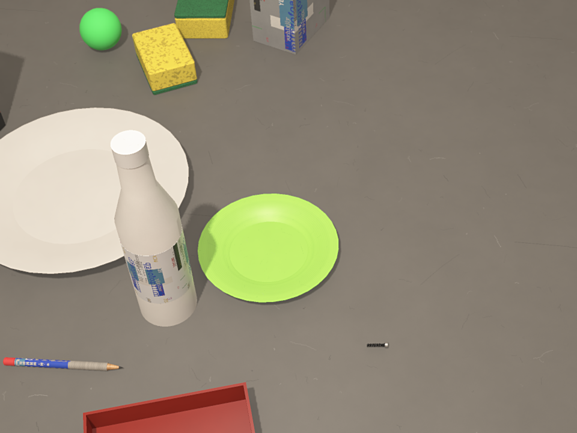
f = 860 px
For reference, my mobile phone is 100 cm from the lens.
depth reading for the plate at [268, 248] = 94.6 cm
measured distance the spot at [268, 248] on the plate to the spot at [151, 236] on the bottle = 19.2 cm
